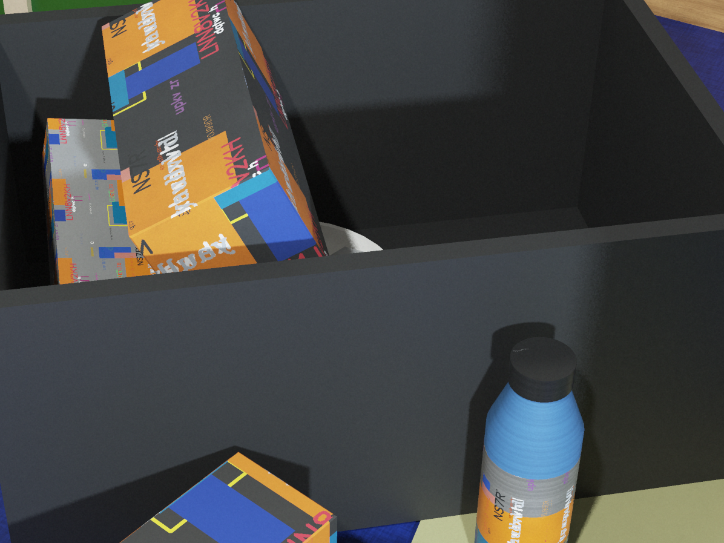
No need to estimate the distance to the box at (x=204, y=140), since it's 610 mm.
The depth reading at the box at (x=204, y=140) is 610 mm.
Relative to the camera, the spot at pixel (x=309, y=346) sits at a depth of 596 mm.
